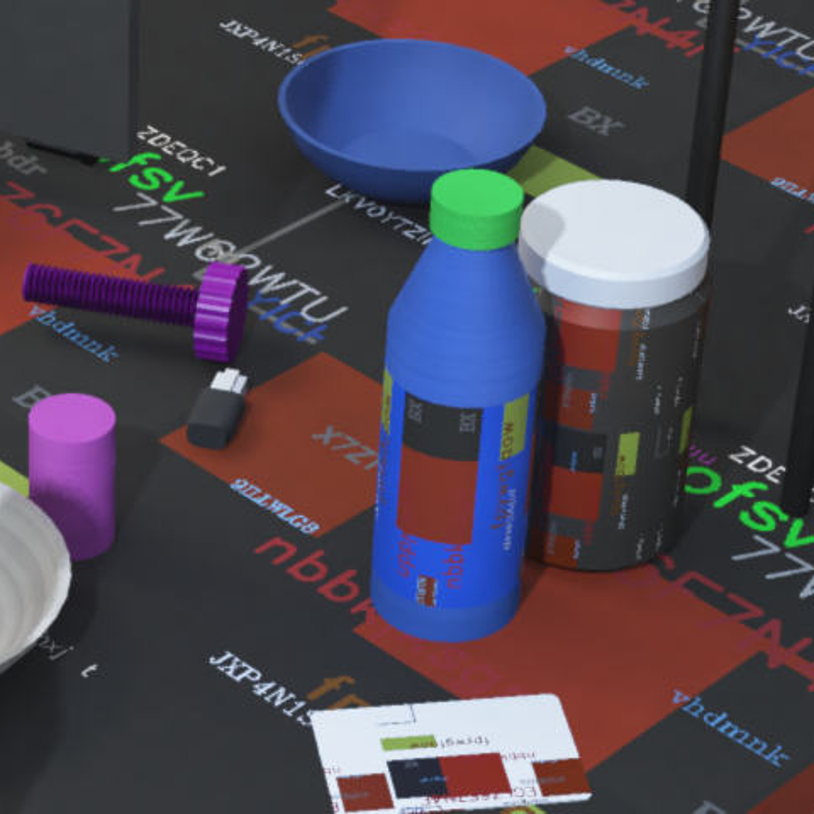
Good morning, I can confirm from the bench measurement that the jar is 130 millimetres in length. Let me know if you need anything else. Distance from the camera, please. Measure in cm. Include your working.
Actual size = 13.0 cm (your figure)
Edge pixels: (612, 180), (621, 568)
Size in pixels = sqrt((621 - 612)^2 + (568 - 180)^2) = 388 px
Focal length: about 3250 px
Distance from the camera = focal length * actual size / size in pixels = 3250 * 13.0 / 388 = 108.9 cm
